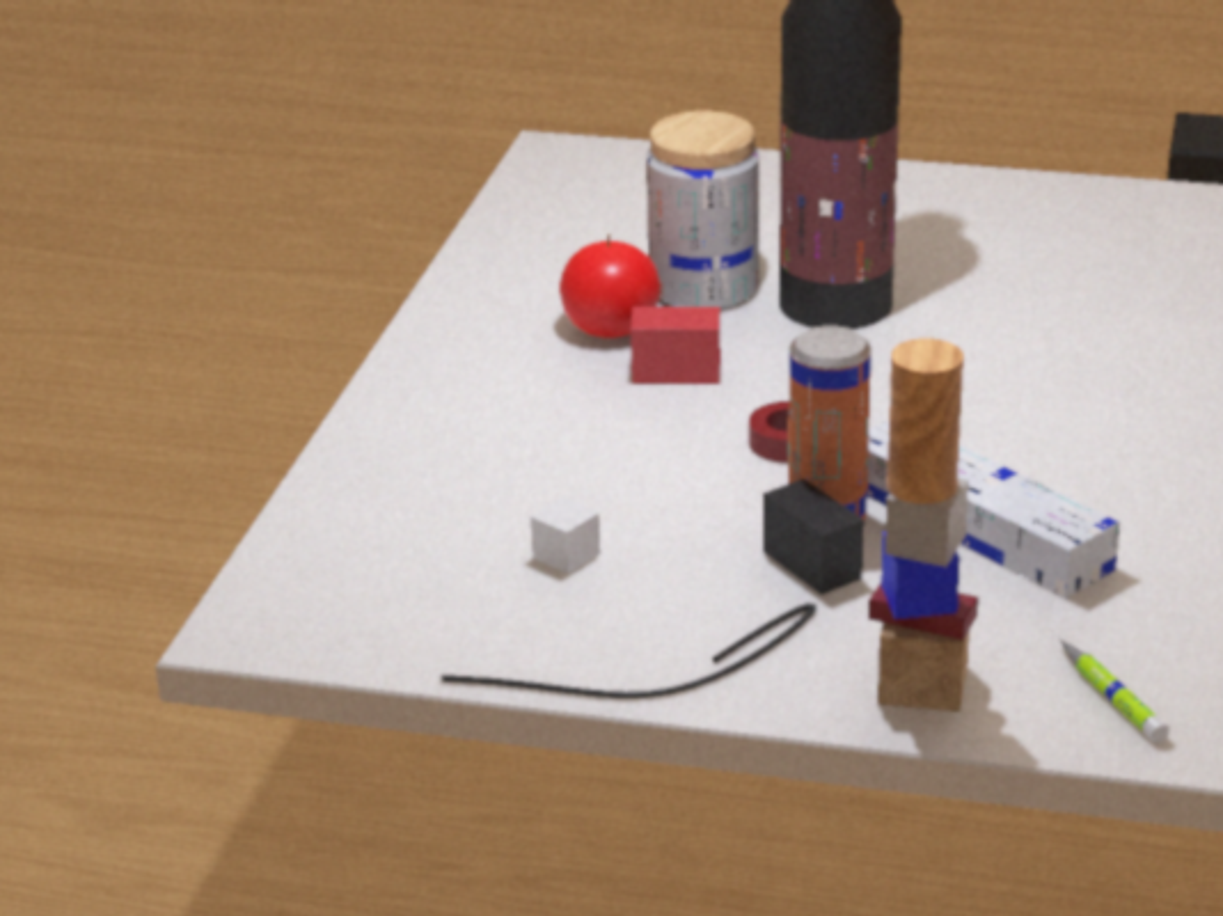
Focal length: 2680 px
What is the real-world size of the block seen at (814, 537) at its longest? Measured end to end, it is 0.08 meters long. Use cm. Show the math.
True size = 8.0 cm (your figure)
So the length is 8.0 cm.
